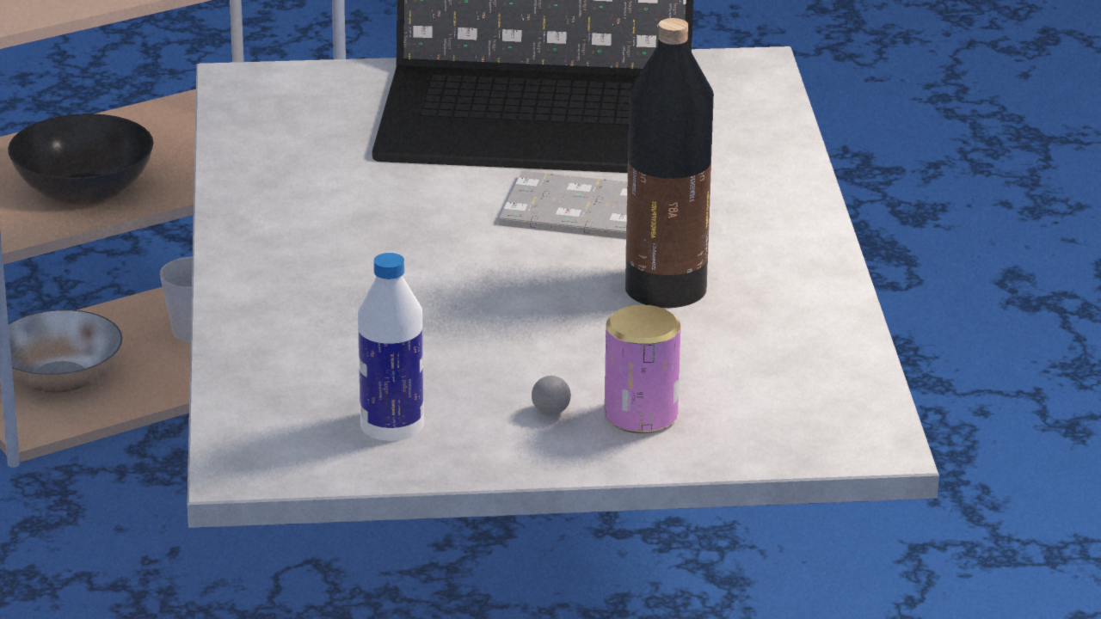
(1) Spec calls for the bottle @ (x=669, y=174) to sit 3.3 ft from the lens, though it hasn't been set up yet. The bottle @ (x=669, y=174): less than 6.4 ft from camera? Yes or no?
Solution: no
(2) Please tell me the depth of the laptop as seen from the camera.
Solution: about 13 ft
